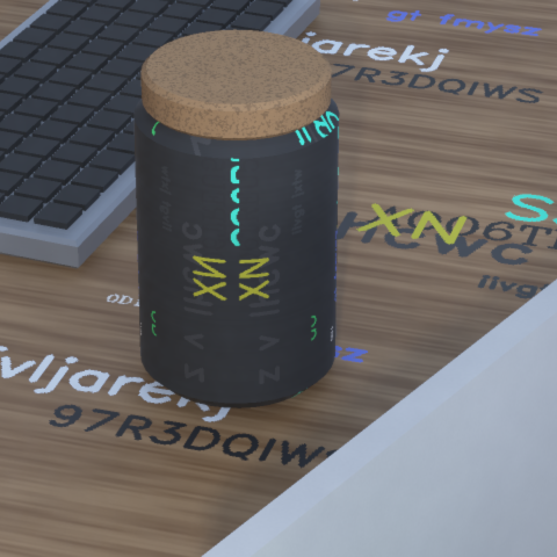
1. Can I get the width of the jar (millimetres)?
Approximately 78 mm.
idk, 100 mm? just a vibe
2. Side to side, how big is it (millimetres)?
Approximately 78 mm.
